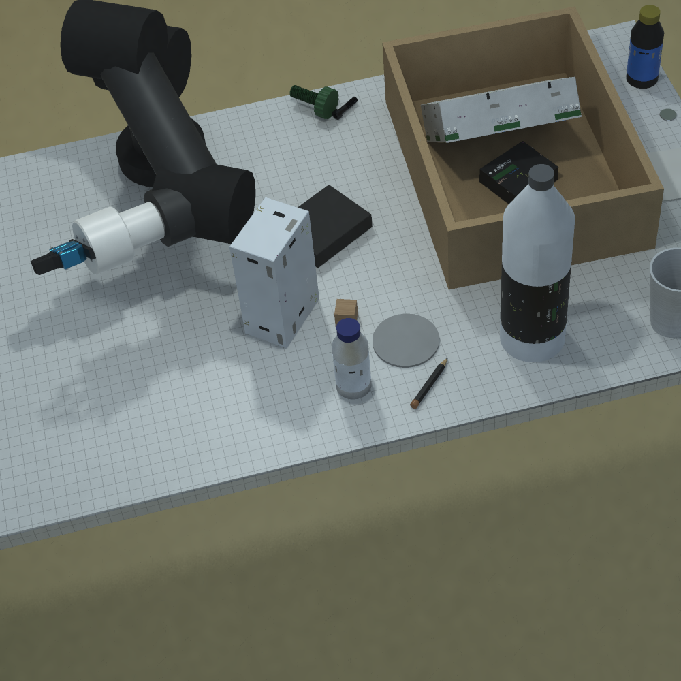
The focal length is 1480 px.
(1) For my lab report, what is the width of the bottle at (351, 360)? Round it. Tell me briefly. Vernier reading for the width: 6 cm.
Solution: Measured across, the bottle at (351, 360) comes to 6 cm.
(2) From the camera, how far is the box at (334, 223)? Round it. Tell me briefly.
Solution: The camera depth at the box at (334, 223) is 274 cm.
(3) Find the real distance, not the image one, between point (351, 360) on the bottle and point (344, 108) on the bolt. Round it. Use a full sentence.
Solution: Measured in 3D, the distance from point (351, 360) on the bottle to point (344, 108) on the bolt is 72 cm.
